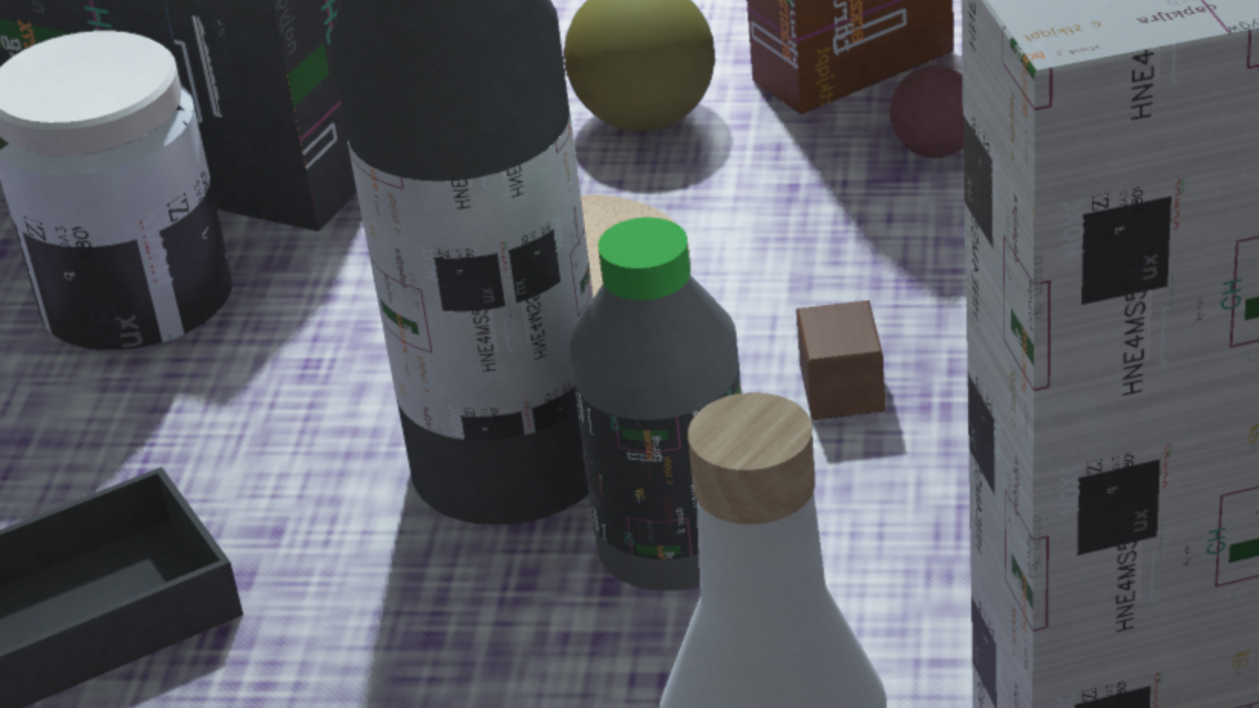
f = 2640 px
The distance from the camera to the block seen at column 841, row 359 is 99.5 centimetres.
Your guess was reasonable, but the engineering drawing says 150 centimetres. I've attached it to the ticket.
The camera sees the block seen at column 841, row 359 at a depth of 150 centimetres.
